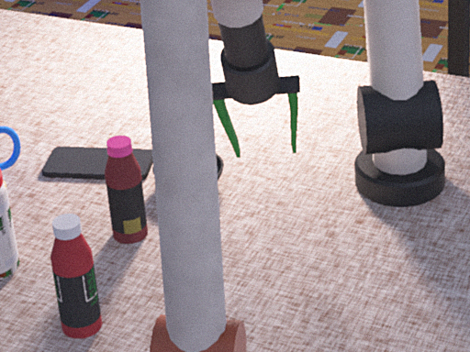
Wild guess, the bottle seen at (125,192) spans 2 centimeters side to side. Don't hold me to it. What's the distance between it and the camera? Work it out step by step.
Real size ≈ 4.3 cm
Edges: (106, 191), (142, 187)
Size in pixels = √((142 − 106)² + (191 − 187)²) = 36 px
Focal length ≈ 1240 px
Distance = focal length × real size / size in pixels = 1240 × 4.3 / 36 = 148.1 cm
